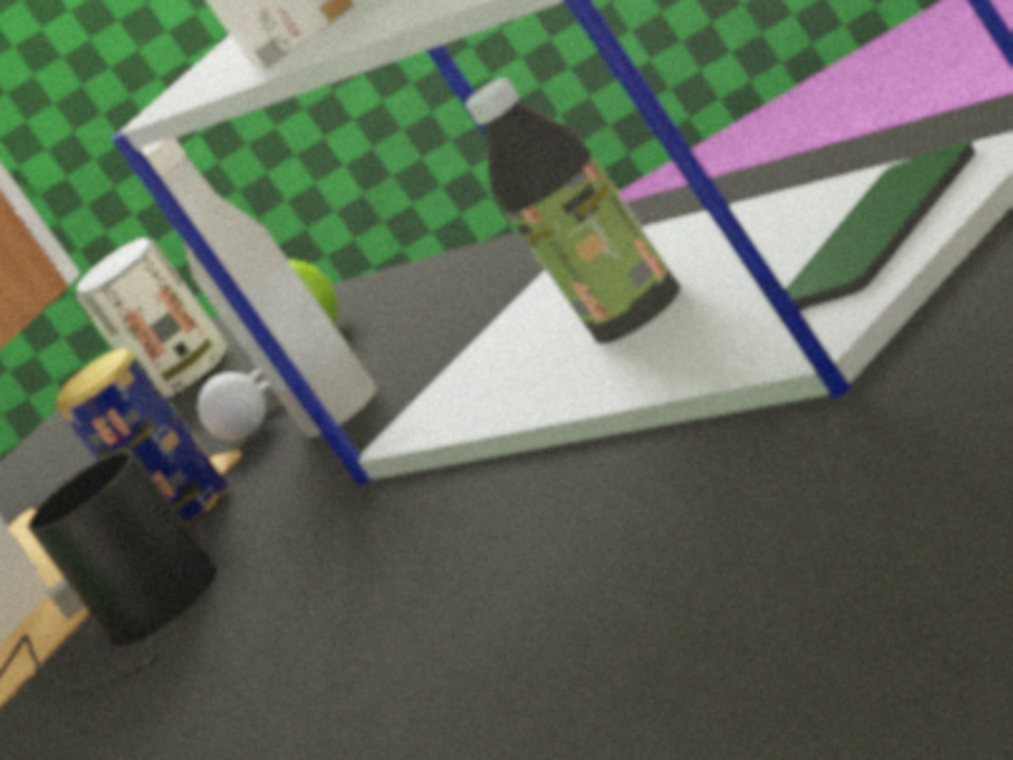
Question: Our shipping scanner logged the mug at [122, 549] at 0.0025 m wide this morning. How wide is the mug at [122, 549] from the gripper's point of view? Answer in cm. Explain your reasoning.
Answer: 0.0025 m can't be right, so I'll go by the picture.
Depth: about 245.1 cm
Opposite edges: (72, 586), (173, 511)
Apparent size = sqrt((173 - 72)^2 + (586 - 511)^2) = 126 px
Focal length: about 3750 px
Real size = depth * apparent size / focal length = 245.1 * 126 / 3750 = 8.2 cm
